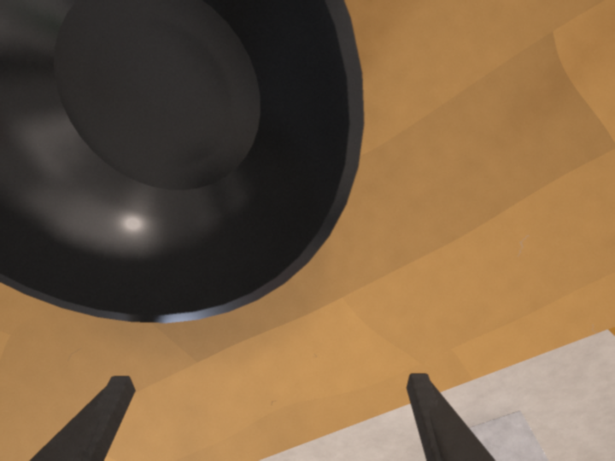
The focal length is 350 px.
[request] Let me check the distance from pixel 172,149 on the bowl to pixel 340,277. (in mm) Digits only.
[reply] 79
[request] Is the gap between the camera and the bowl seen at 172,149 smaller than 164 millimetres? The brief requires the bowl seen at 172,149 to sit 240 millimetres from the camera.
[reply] Yes
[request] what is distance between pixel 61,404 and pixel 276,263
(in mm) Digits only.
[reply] 171
